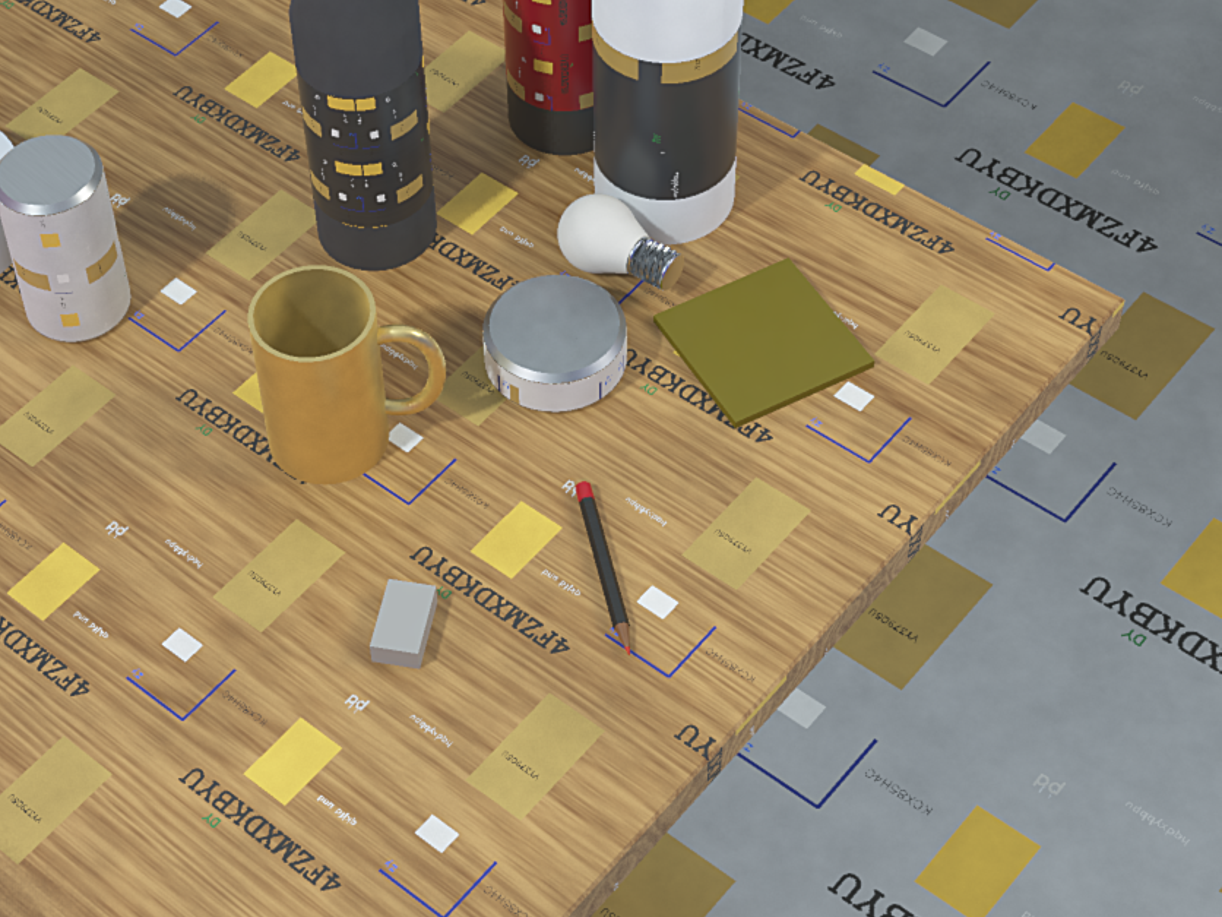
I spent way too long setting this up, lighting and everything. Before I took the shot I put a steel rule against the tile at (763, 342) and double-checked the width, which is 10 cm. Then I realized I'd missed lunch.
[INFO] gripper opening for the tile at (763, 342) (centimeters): 10
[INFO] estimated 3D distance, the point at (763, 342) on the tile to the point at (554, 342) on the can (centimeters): 14
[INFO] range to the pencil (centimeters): 151
